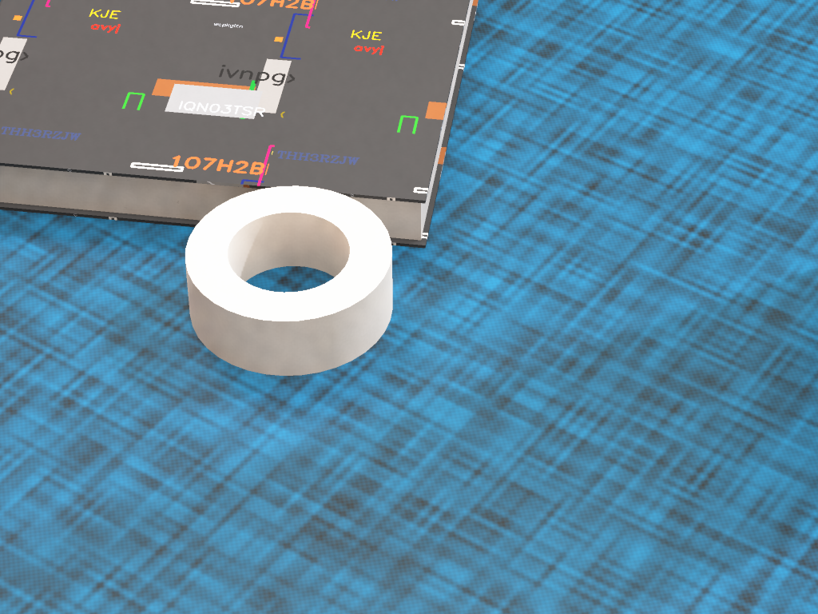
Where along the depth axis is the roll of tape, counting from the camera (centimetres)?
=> 61.7 centimetres
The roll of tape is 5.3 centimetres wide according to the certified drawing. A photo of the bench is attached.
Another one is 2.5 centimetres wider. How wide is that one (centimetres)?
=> 7.8 centimetres
